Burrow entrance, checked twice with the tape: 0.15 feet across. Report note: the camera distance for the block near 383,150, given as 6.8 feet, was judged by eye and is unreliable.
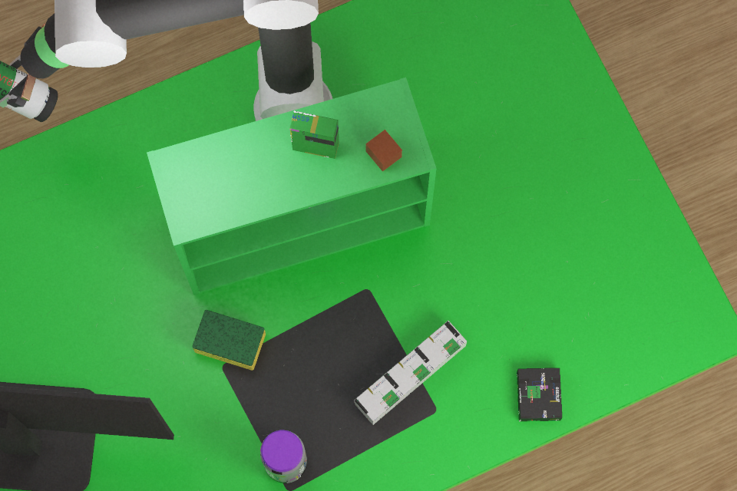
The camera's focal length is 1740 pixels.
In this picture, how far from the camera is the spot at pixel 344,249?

Approximately 9.4 feet

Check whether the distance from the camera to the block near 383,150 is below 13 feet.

Yes

